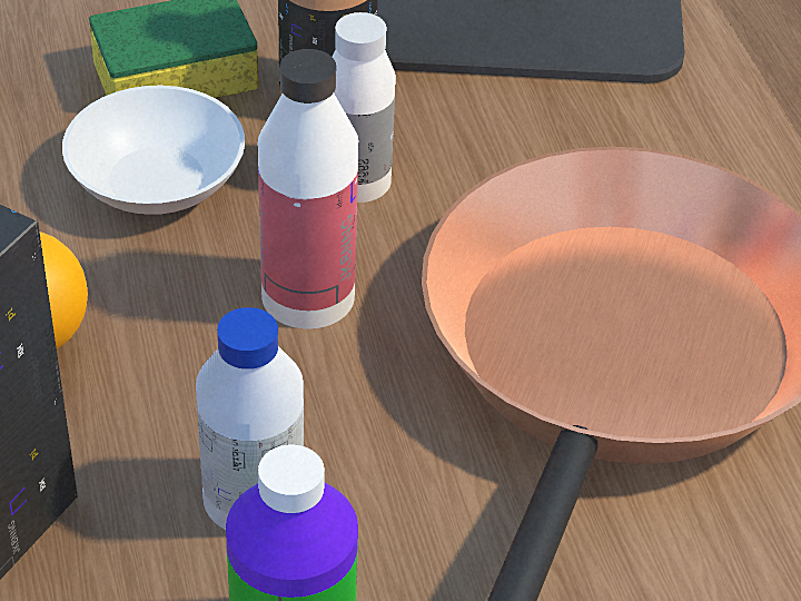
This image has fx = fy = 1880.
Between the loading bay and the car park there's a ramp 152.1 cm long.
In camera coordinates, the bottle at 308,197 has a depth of 103 cm.
